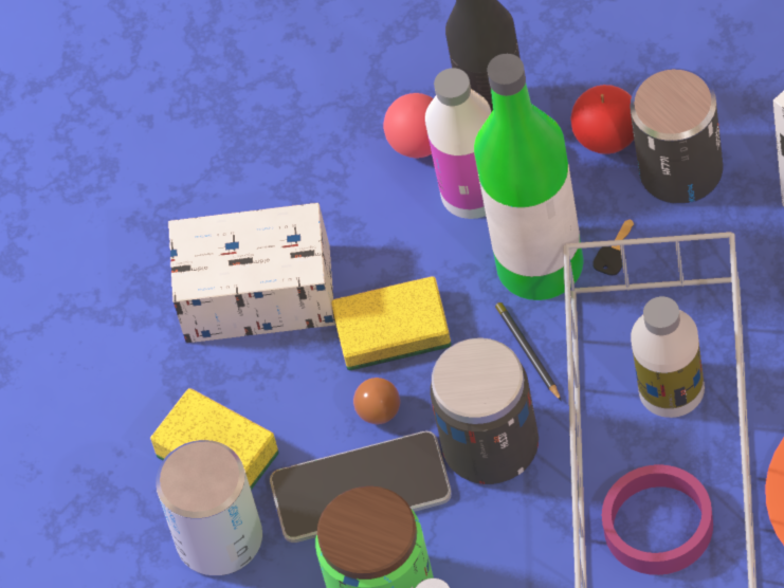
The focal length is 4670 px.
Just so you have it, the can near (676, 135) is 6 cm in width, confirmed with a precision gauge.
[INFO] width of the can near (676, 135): 6 cm
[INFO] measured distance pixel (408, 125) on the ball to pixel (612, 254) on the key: 18 cm
